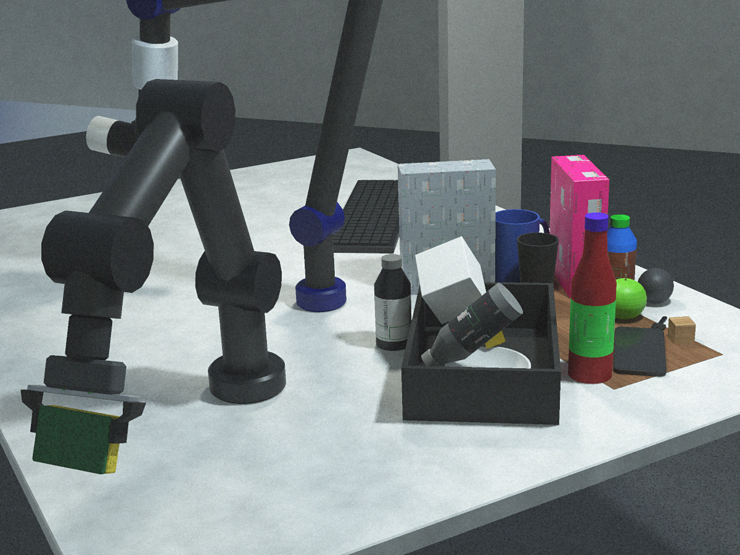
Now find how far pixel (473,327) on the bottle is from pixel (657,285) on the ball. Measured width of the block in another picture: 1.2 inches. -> about 16.2 inches
